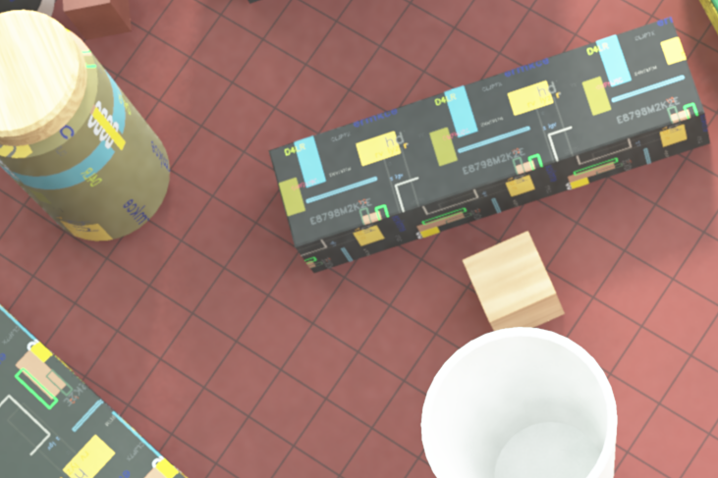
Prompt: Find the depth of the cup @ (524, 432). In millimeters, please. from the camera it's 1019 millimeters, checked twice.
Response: 1019 millimeters.

